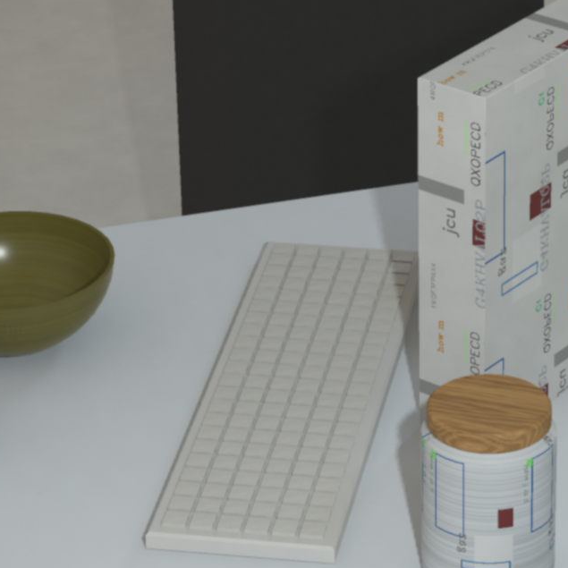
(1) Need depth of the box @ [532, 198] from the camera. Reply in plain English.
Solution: Somewhere near 7.6 ft.
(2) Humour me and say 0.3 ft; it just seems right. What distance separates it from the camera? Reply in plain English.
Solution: The camera is 7.6 ft from the box @ [532, 198].
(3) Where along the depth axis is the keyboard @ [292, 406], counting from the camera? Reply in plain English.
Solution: The depth is 7.9 ft.
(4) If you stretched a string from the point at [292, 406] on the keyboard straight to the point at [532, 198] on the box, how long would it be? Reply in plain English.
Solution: ~0.8 ft
